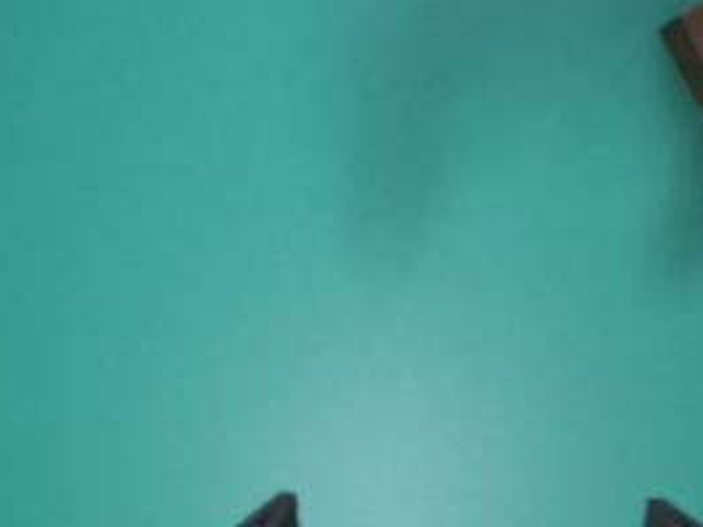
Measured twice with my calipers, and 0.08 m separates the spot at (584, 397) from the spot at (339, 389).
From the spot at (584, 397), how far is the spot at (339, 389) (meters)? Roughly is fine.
0.08 m.
